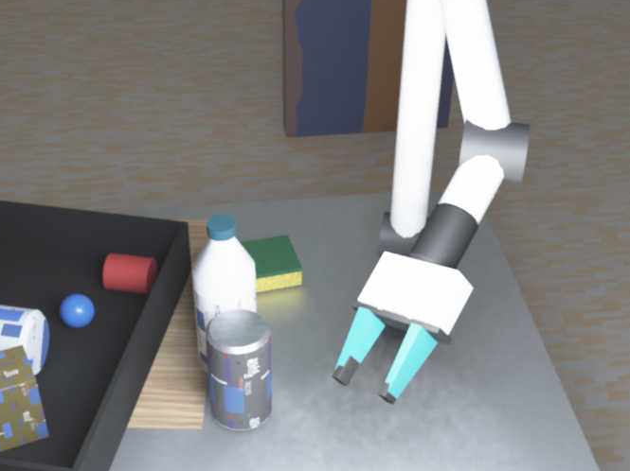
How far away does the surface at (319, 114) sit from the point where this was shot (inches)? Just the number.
106.9

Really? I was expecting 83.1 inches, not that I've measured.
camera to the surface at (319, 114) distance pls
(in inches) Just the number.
106.9

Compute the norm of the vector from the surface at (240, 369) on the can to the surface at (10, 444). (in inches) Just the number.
10.1

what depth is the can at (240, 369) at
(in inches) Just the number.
40.9

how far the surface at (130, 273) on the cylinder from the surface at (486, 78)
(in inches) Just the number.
20.6

